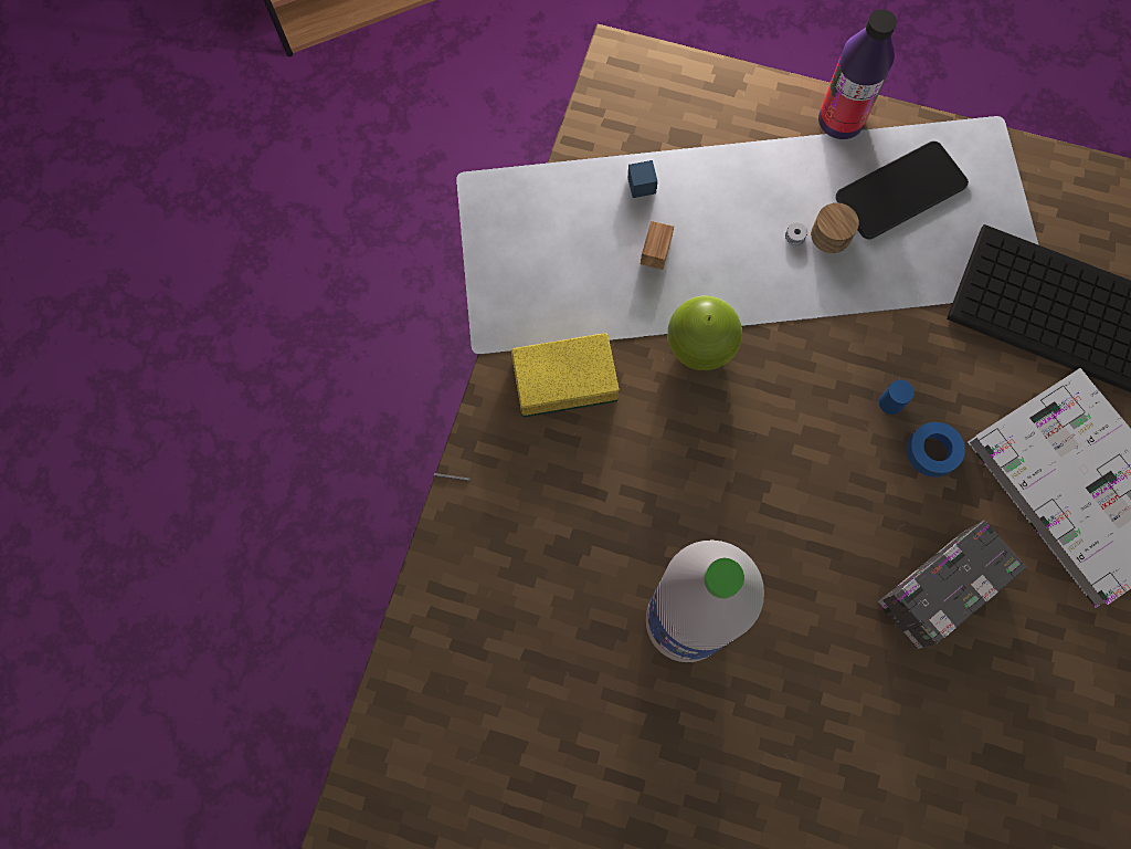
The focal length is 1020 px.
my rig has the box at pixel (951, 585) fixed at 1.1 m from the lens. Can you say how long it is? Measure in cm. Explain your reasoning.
Depth = 110.0 cm (given)
Edge pixels: (900, 628), (1003, 541)
Size in the image = √((1003 - 900)² + (628 - 541)²) = 135 px
Real size = depth · size in the image / focal length = 110.0 · 135 / 1020 = 14.6 cm
